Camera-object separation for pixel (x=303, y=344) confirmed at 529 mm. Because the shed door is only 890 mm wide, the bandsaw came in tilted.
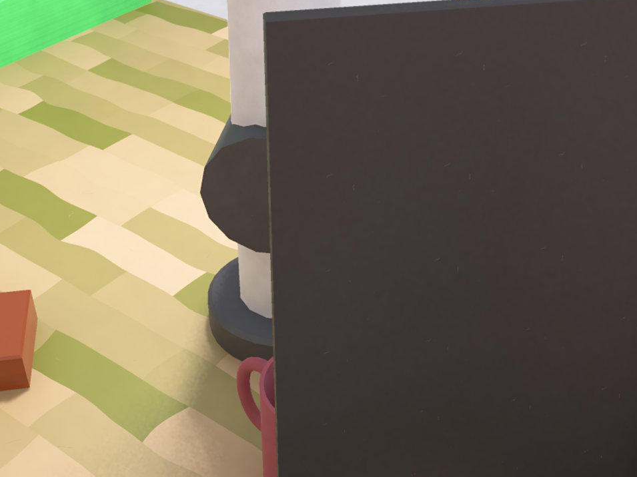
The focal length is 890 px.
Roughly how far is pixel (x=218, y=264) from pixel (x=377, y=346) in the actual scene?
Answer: 541 mm
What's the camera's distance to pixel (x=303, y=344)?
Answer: 529 mm
